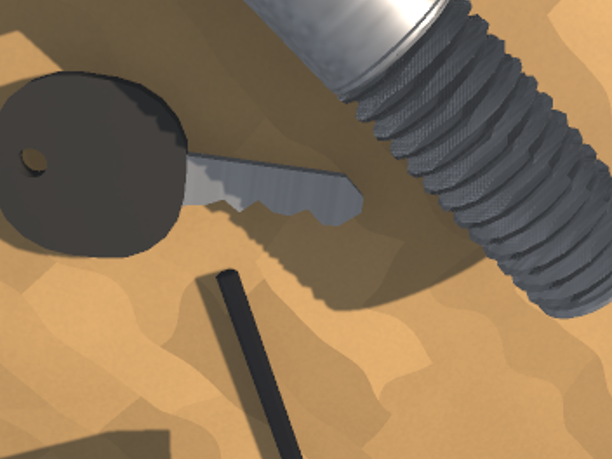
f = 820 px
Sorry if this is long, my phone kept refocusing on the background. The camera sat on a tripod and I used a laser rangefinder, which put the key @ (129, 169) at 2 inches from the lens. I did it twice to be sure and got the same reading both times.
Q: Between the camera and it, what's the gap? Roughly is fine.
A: That's 2 inches.
